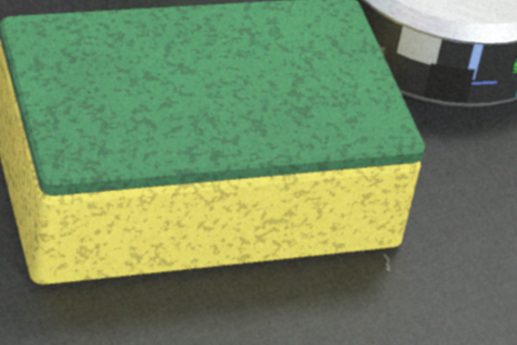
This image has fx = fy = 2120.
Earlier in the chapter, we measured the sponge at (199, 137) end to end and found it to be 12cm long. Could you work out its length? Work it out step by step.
Real size ~ 12.0 cm, as given
There's nothing to calculate: the length is 12.0 cm.
